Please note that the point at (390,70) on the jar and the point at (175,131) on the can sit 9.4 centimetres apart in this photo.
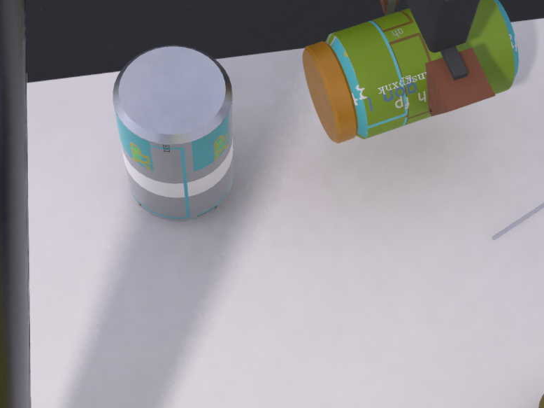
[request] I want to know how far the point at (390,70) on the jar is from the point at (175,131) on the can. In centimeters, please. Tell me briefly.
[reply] 9.4 cm
